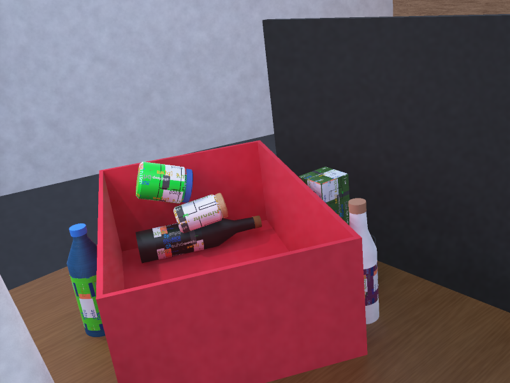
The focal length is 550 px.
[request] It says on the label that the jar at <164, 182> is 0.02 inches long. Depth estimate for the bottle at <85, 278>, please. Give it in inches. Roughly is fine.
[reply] 40 inches
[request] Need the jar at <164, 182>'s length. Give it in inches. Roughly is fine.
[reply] That 0.02 inches doesn't fit this picture. I'd estimate 5 inches.
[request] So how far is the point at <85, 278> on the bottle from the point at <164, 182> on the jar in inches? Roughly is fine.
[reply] 12 inches
